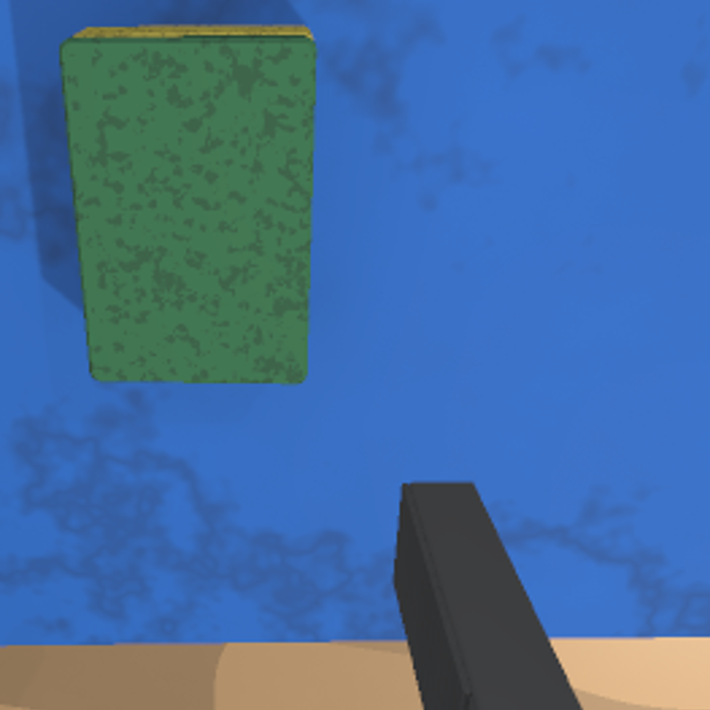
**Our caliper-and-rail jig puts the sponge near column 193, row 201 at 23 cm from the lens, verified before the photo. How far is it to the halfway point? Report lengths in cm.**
11.5 cm.

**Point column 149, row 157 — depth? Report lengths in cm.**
Approximately 22.2 cm.

